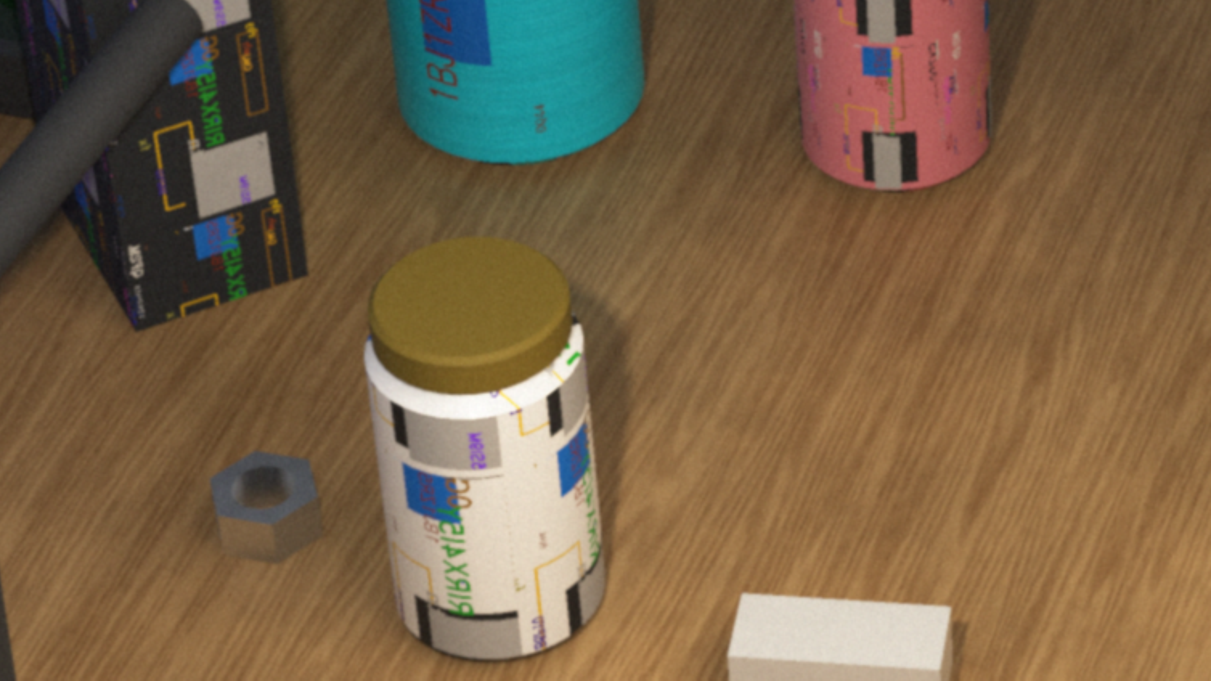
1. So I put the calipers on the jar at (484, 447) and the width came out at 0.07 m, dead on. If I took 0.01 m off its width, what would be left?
0.06 m.
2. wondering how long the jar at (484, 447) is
0.14 m.
